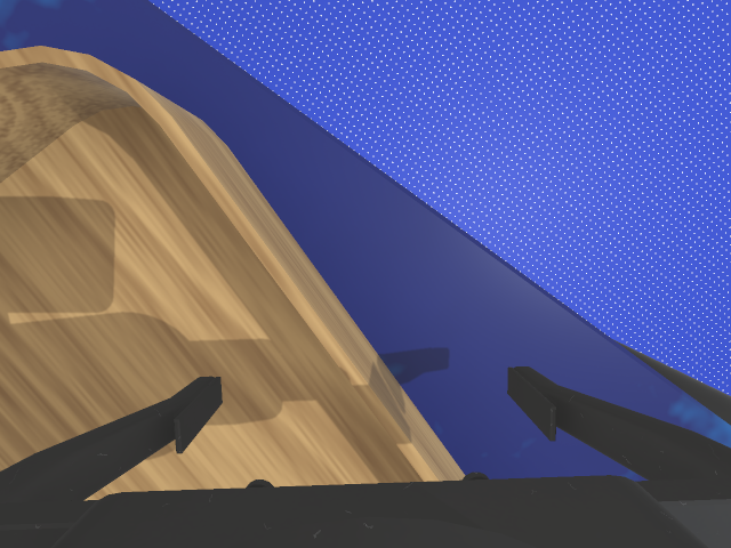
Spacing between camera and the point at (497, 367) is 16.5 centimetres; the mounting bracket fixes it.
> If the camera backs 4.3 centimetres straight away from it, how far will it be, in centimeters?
It works out to 20.8 centimetres.
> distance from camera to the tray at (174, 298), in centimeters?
That's 15.7 centimetres.
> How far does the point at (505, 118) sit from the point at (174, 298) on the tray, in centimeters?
It comes to 105 centimetres.
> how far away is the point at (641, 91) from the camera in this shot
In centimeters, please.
100.1 centimetres.
